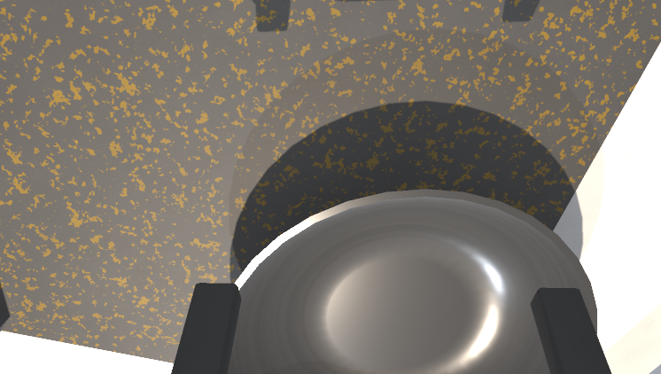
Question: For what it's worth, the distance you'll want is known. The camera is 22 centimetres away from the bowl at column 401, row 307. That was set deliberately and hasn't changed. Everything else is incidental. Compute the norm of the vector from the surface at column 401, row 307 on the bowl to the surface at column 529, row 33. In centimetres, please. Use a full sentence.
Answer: Between the surface at column 401, row 307 on the bowl and the surface at column 529, row 33, the distance is 12.8 centimetres.

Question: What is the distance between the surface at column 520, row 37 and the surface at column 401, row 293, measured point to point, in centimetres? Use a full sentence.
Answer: Measured point to point, the surface at column 520, row 37 and the surface at column 401, row 293 are 11.8 centimetres apart.

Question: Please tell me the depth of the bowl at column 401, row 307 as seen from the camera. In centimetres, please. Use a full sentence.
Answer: The distance between the lens and the bowl at column 401, row 307 is 22 centimetres.

